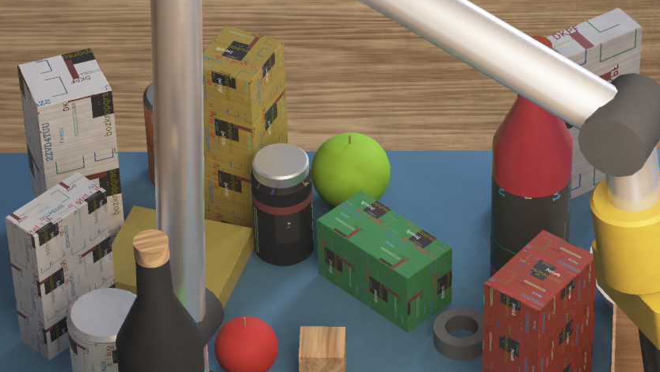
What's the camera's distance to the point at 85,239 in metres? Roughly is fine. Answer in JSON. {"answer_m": 2.6}
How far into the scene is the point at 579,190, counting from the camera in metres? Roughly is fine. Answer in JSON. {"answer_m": 2.9}
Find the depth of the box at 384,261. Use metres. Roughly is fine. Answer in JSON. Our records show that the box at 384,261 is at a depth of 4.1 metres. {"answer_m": 4.1}
